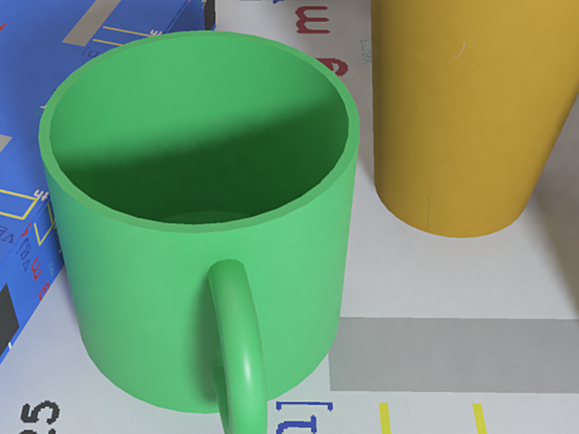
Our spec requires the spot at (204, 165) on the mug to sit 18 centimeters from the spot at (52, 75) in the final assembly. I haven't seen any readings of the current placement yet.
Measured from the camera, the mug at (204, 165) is 32 centimeters away.
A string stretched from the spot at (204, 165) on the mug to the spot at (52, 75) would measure 7 centimeters.
